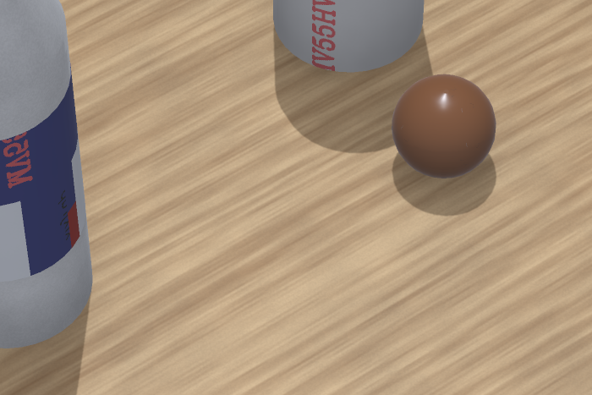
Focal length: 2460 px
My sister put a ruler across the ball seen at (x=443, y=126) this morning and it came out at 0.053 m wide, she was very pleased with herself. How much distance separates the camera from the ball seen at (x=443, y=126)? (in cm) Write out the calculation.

True size ≈ 5.3 cm, as given
Edges: (407, 89), (480, 162)
Size in pixels = √((480 - 407)² + (162 - 89)²) = 103 px
Distance from the camera = focal length · true size / size in pixels = 2460 · 5.3 / 103 = 126.6 cm
